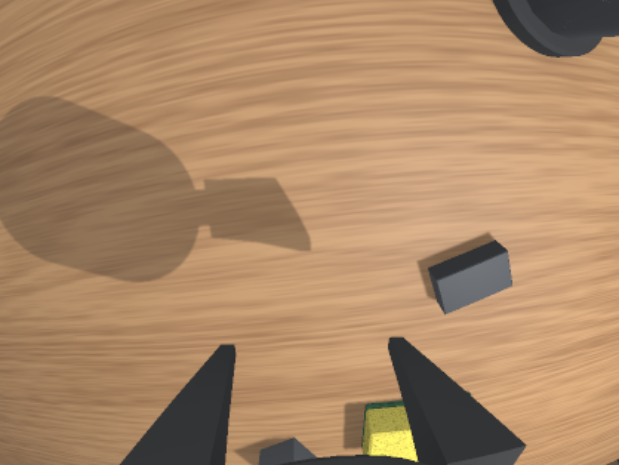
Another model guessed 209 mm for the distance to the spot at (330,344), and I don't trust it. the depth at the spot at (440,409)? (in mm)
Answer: About 120 mm from the camera.
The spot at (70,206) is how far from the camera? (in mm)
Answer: Its depth is about 222 mm.
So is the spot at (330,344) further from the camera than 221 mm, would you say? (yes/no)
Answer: yes
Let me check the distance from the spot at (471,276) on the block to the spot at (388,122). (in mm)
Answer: It's about 111 mm.
